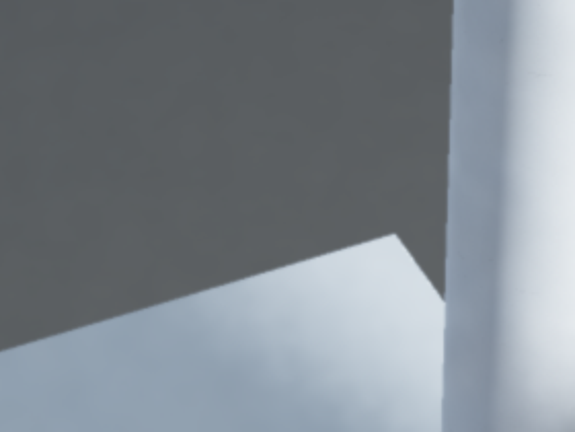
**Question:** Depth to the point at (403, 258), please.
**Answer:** 125.9 centimetres

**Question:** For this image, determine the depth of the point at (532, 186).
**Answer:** 60.9 centimetres

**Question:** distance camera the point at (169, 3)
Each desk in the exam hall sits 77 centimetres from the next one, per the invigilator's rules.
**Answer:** 293.7 centimetres

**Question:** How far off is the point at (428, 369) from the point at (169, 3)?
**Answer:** 181.4 centimetres

